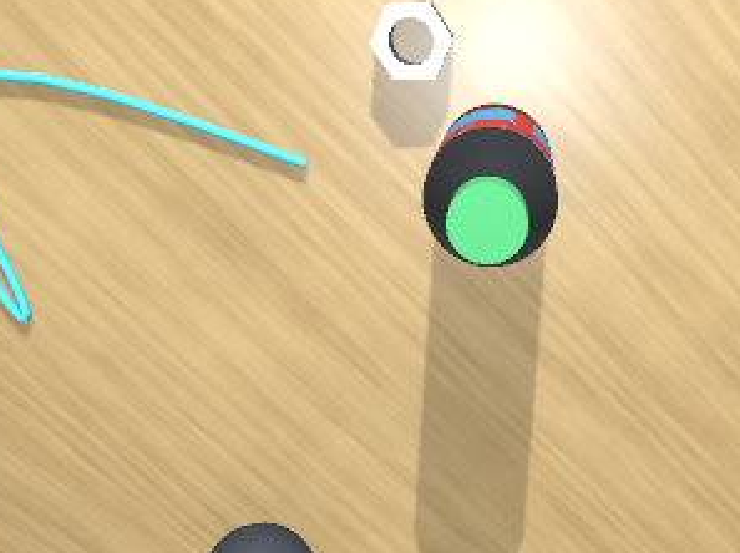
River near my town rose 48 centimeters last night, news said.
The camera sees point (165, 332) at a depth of 53.5 centimeters.
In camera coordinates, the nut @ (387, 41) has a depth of 46 centimeters.
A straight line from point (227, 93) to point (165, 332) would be 12.9 centimeters long.
